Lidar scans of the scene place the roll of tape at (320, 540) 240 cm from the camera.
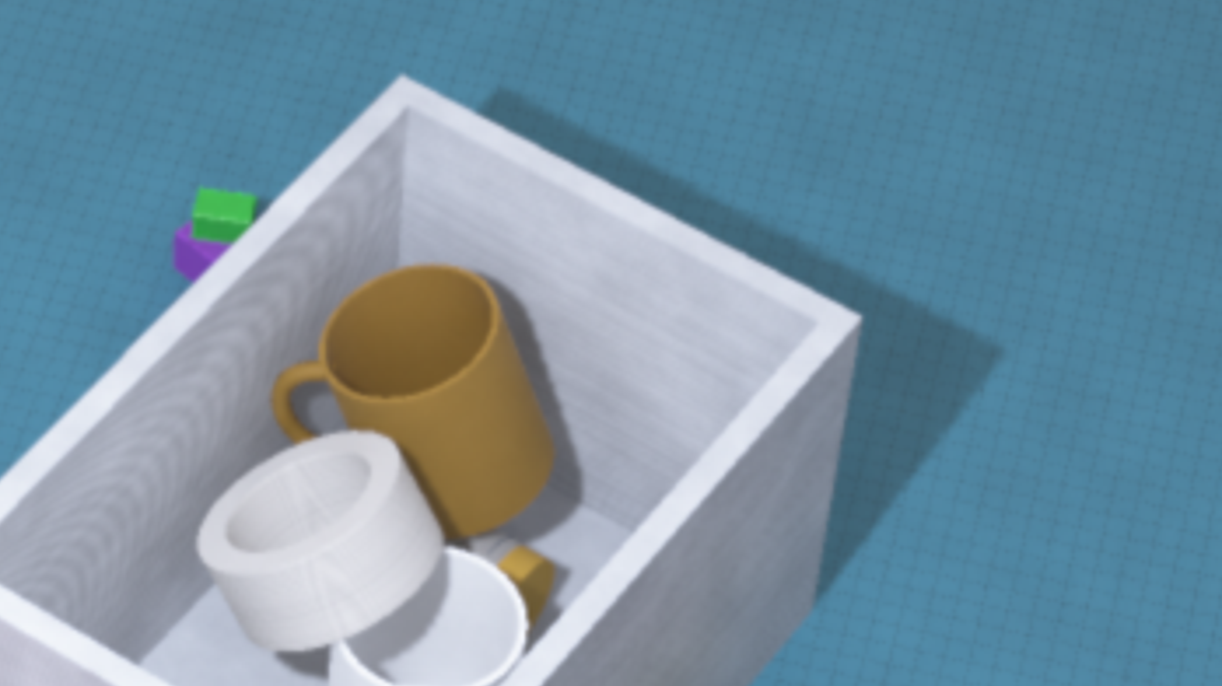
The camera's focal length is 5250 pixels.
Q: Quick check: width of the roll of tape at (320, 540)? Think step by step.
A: Depth ≈ 240.0 cm, as given
Opposite edges: (223, 590), (417, 493)
Size in the image = √((417 − 223)² + (590 − 493)²) = 217 px
Real size = depth × size in the image ÷ focal length = 240.0 × 217 ÷ 5250 = 9.9 cm
